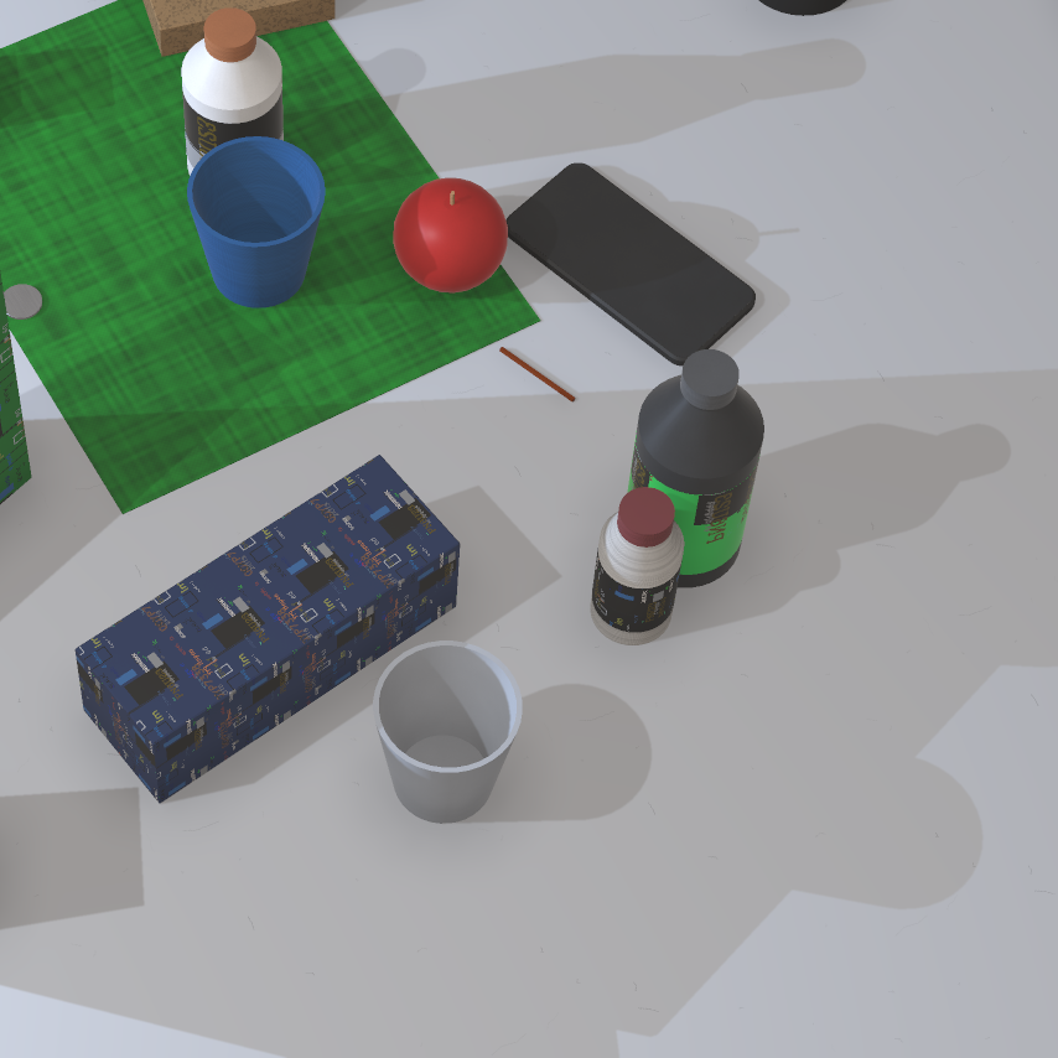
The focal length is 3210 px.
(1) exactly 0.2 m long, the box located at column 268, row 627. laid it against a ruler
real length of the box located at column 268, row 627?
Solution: 0.2 m
